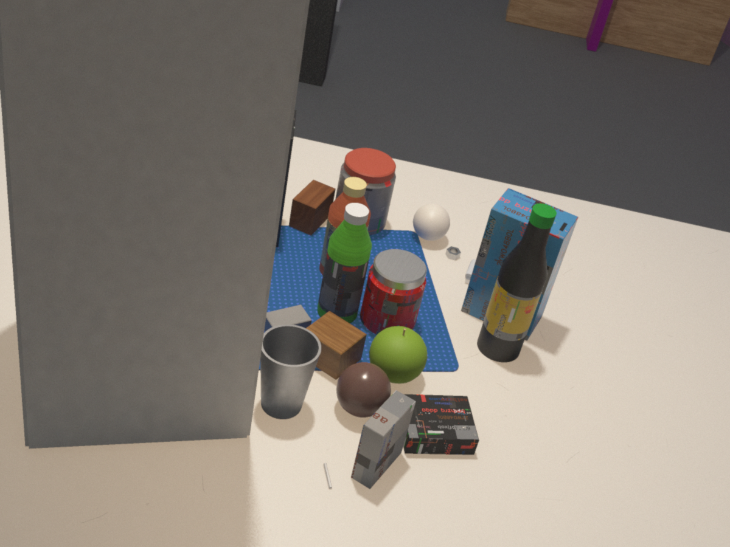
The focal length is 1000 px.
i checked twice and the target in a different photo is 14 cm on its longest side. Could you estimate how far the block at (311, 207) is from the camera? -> 146 cm
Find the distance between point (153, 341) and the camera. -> 104 cm
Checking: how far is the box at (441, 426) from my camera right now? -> 119 cm
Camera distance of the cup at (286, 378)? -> 114 cm
